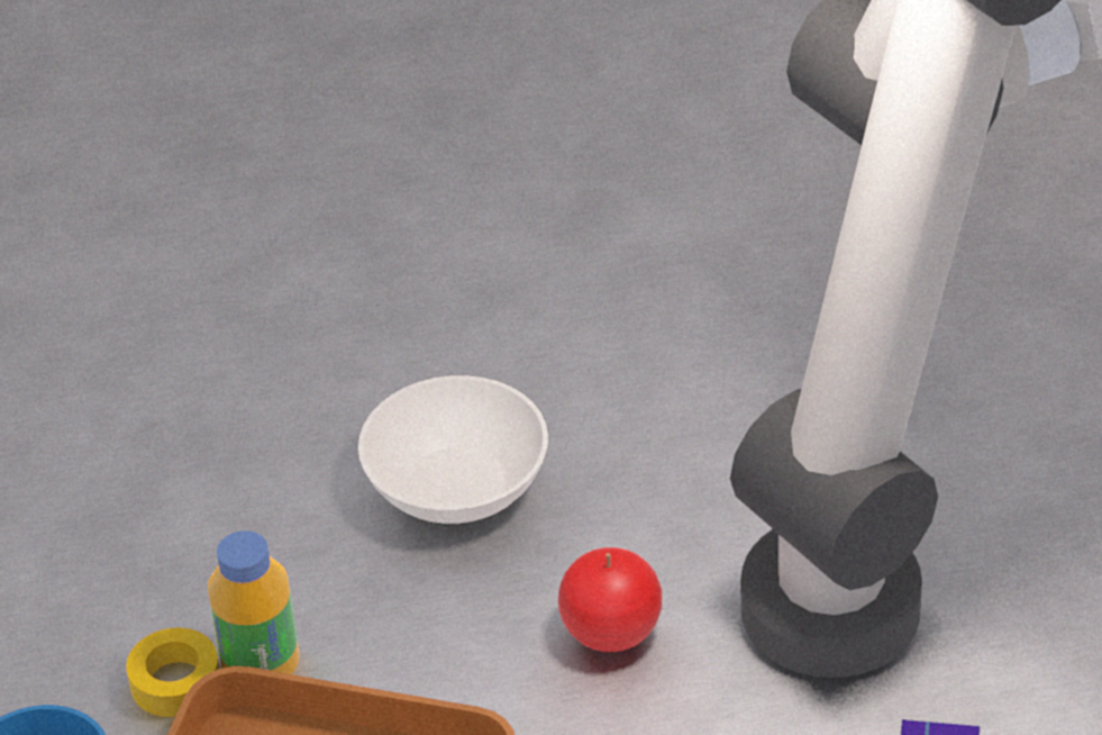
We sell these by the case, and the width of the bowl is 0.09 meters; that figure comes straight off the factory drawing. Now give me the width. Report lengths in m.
0.09 meters
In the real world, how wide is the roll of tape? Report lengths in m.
0.04 meters
